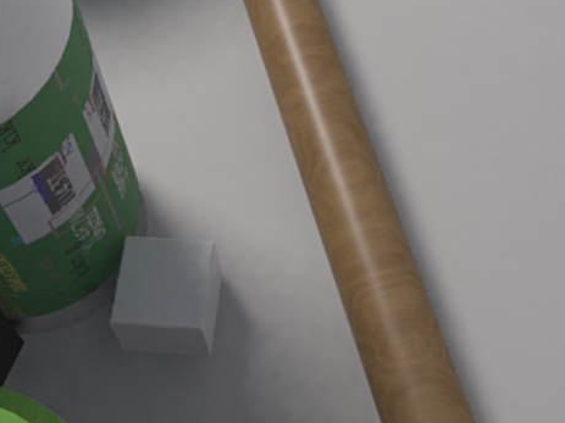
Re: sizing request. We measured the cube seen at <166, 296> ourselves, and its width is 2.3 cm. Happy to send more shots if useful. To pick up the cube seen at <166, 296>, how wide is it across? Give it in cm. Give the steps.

Real size ≈ 2.3 cm (from the question)
There's nothing to calculate: the width is 2.3 cm.
